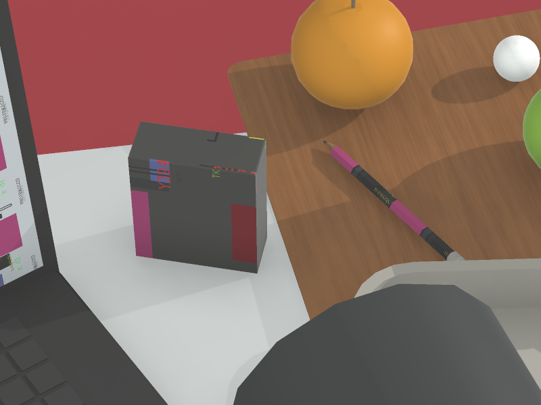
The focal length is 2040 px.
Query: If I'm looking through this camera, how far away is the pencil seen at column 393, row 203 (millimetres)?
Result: 1182 millimetres
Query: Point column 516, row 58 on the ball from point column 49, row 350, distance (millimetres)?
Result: 345 millimetres
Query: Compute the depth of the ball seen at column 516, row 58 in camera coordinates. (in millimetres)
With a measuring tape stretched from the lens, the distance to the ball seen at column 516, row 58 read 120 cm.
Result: 1200 millimetres
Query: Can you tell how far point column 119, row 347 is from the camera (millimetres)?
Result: 1071 millimetres
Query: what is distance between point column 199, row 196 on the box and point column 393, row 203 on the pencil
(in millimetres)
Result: 123 millimetres
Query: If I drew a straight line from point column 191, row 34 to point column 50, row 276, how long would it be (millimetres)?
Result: 501 millimetres
